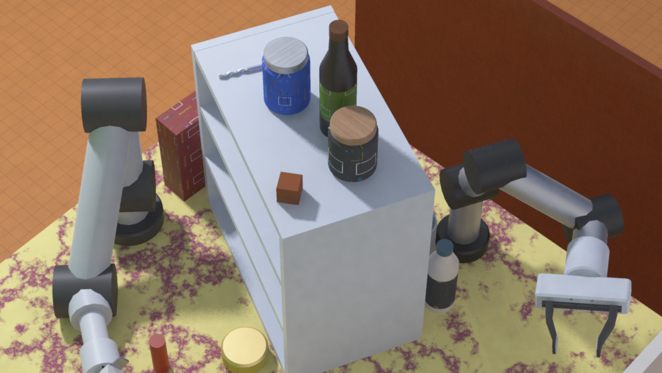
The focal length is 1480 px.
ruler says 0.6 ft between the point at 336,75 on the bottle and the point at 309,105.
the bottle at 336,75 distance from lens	8.1 ft
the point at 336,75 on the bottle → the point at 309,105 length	0.6 ft
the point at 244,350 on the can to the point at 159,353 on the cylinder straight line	0.5 ft
